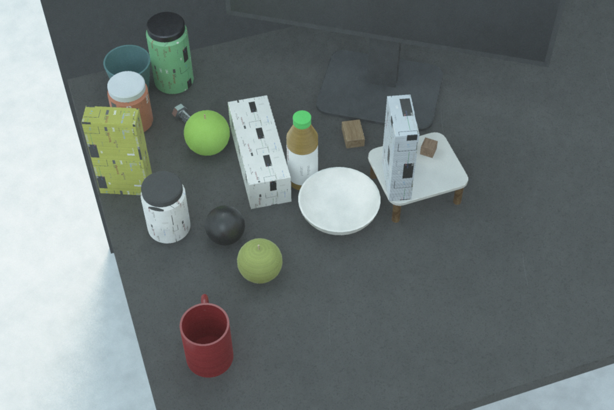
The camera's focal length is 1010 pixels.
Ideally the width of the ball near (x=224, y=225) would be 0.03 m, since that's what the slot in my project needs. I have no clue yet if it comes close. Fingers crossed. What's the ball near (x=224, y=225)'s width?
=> Somewhere near 0.07 m.
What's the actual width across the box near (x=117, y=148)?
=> About 0.1 m.
